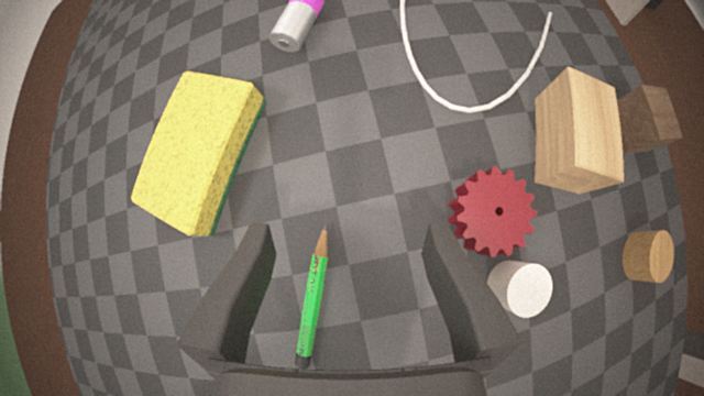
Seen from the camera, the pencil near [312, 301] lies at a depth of 165 millimetres.
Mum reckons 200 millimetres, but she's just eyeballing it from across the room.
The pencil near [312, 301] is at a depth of 165 millimetres.
